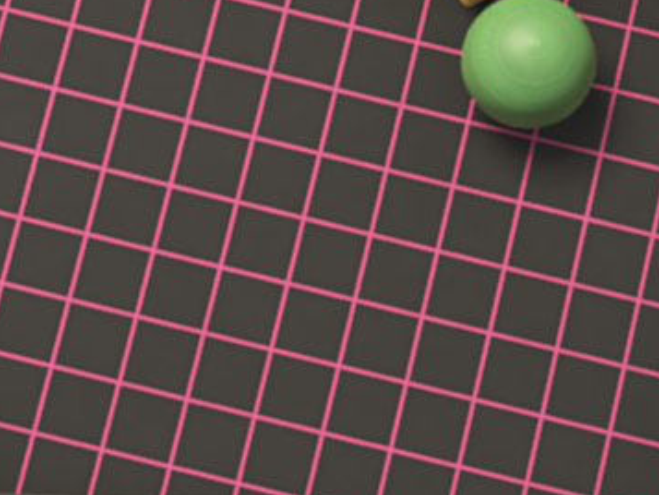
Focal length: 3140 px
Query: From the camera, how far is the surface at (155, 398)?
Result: Close to 119.1 centimetres.
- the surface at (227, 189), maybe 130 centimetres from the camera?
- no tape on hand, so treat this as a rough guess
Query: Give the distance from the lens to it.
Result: About 121 centimetres from the camera.
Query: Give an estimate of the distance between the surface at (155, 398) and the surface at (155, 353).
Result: ~1.7 centimetres
